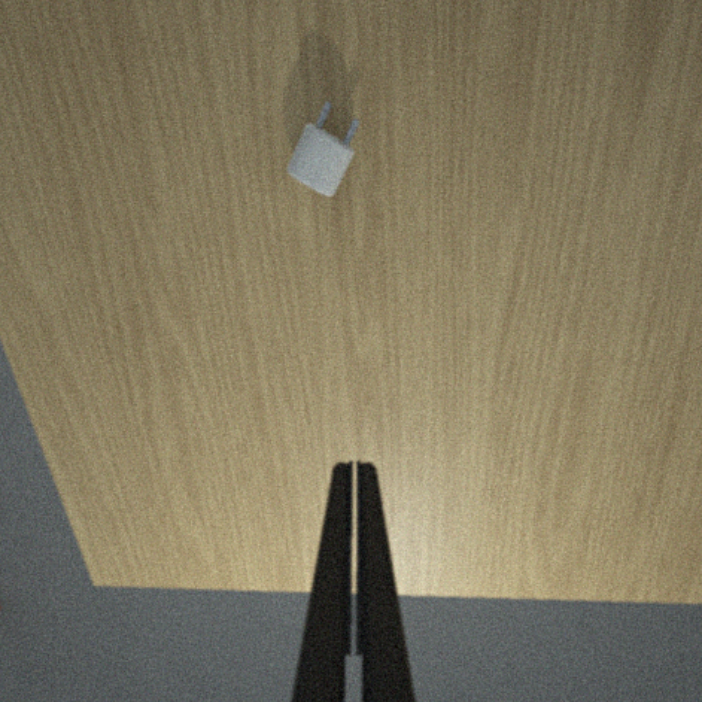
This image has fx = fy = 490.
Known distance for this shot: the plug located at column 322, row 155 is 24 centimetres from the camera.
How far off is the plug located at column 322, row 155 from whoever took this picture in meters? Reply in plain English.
The stated value is 0.24 m.
